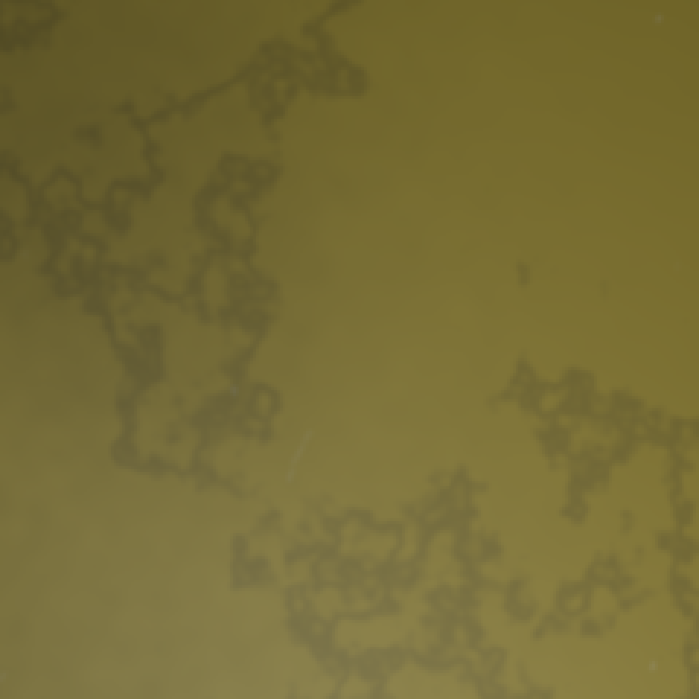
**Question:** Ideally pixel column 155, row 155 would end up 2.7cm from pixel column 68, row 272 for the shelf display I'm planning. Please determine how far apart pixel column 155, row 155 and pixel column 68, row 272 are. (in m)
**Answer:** Around 0.033 meters

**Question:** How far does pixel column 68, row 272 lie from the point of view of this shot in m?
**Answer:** Around 0.247 meters

